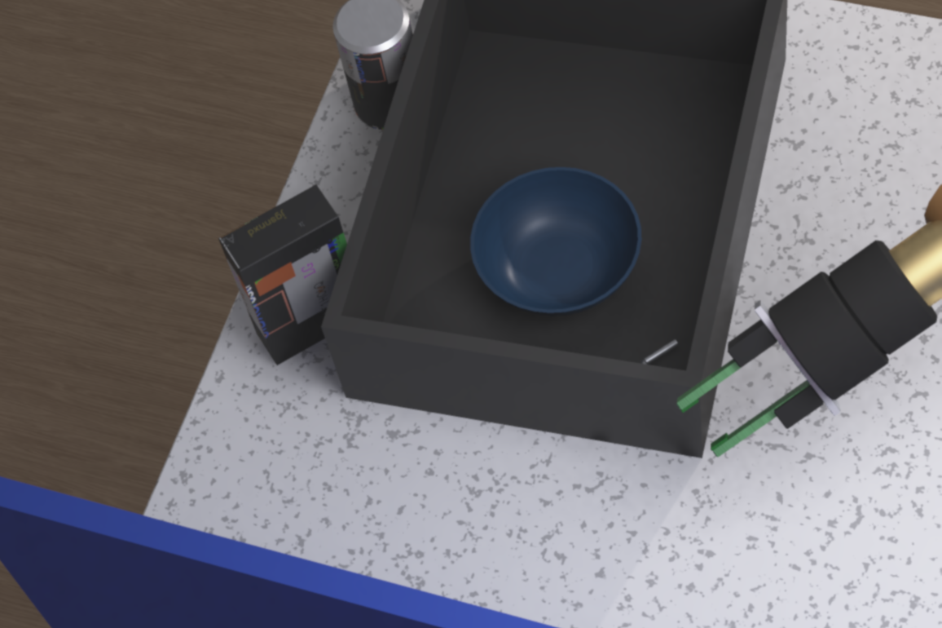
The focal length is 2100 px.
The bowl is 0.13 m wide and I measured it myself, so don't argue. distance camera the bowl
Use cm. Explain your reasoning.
True span = 13.0 cm (from the question)
Edge pixels: (499, 297), (613, 184)
Span in pixels = sqrt((613 - 499)^2 + (297 - 184)^2) = 161 px
Depth = focal length * true span / span in pixels = 2100 * 13.0 / 161 = 169.6 cm
